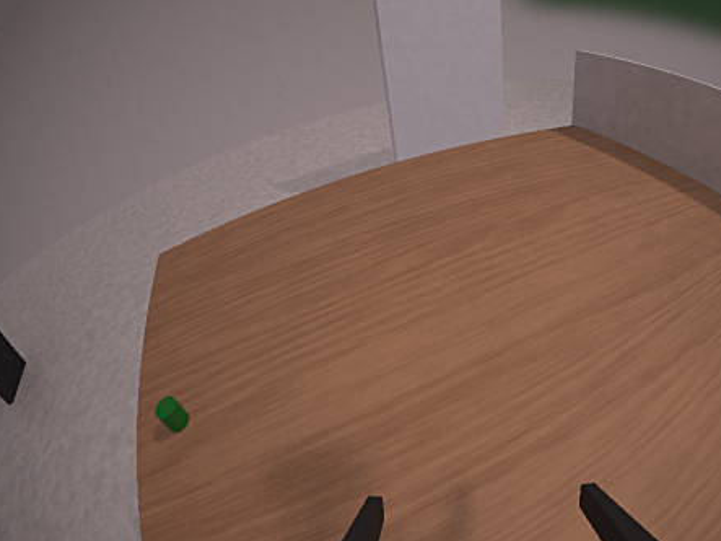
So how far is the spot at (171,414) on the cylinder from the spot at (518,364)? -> 11.2 inches.
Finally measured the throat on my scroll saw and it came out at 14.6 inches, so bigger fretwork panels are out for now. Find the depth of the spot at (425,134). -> 73.6 inches.
